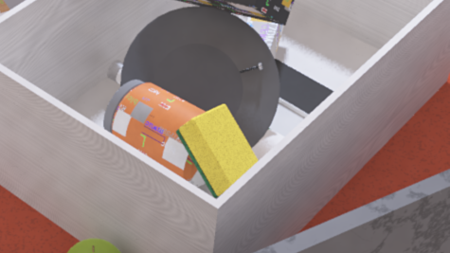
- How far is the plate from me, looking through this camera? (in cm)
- 130.8 centimeters from the camera.
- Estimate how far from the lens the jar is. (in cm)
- Around 115.7 centimeters.
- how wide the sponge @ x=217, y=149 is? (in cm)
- I'd put it at 6.5 centimeters.
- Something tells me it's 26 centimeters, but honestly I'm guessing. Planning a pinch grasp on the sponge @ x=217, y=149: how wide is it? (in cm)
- Looks like 6.5 centimeters.
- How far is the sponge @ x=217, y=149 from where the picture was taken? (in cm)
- 108.4 centimeters from the camera.
